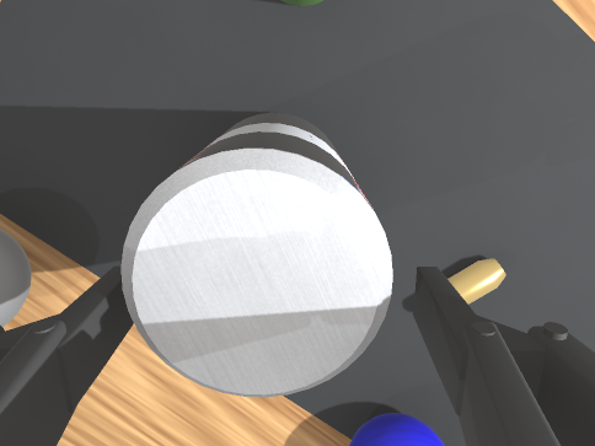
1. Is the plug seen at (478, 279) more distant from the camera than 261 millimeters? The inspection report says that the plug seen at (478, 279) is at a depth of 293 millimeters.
yes
